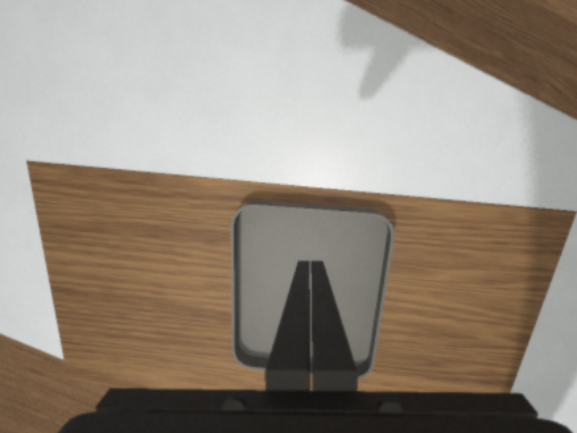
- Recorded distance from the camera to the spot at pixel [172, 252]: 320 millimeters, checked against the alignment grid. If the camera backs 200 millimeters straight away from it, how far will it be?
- 520 millimeters.
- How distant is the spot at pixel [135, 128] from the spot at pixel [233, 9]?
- 141 millimeters.
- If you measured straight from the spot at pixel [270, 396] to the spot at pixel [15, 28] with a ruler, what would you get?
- 391 millimeters.
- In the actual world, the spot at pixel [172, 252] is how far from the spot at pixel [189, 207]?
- 57 millimeters.
